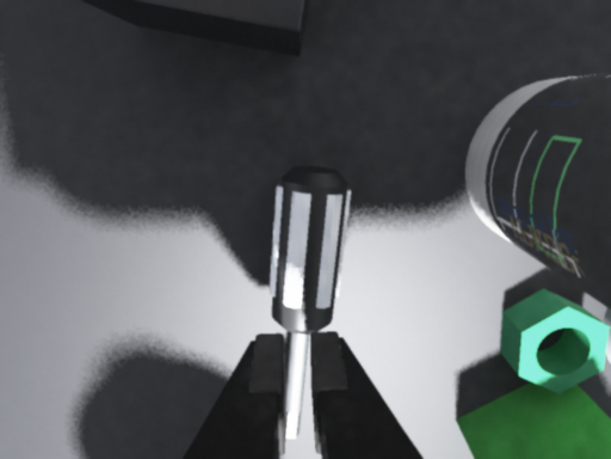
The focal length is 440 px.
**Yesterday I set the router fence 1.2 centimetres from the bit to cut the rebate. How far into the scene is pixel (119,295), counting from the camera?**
14 centimetres

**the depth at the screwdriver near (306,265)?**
11.7 centimetres

